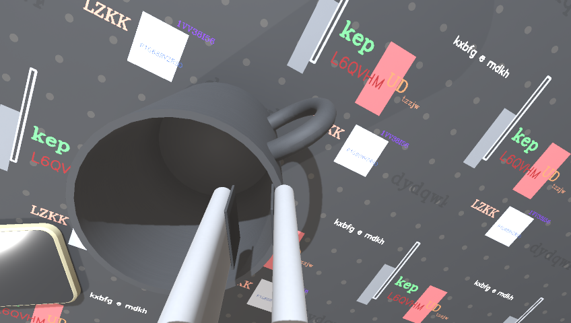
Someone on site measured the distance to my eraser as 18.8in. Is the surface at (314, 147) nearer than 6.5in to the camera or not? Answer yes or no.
no
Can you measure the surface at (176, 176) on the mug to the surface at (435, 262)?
The distance from the surface at (176, 176) on the mug to the surface at (435, 262) is 9.4in.
